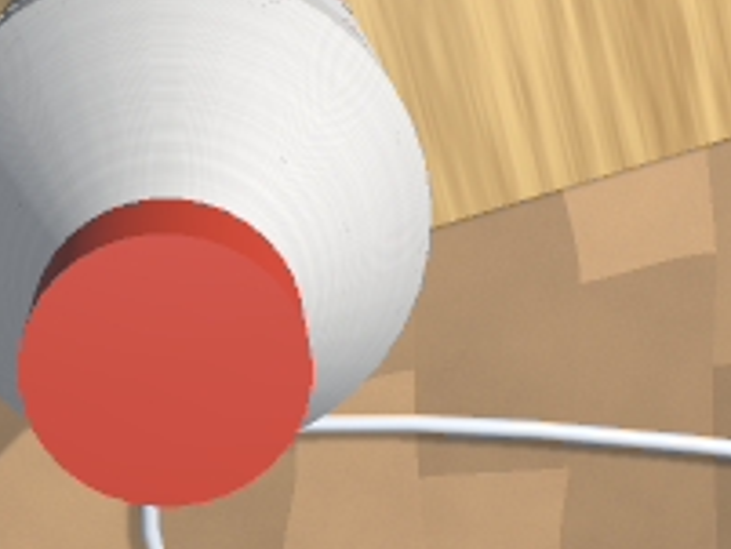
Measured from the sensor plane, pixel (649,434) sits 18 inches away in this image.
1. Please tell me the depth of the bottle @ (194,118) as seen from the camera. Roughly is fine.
9 inches.
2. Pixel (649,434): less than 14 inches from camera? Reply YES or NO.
NO.
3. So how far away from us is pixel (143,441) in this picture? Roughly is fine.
8 inches.
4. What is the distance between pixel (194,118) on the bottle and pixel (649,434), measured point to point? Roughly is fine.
10 inches.
